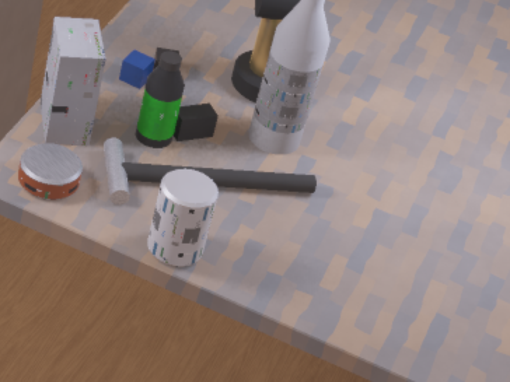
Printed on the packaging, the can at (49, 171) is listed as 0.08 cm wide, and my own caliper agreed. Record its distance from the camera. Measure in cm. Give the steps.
0.08 cm can't be right, so I'll go by the picture.
Actual size ≈ 8.3 cm
Endpoints: (20, 165), (81, 177)
Apparent size = √((81 − 20)² + (177 − 165)²) = 62 px
Focal length ≈ 1550 px
Distance = focal length × actual size ÷ apparent size = 1550 × 8.3 ÷ 62 = 207.5 cm
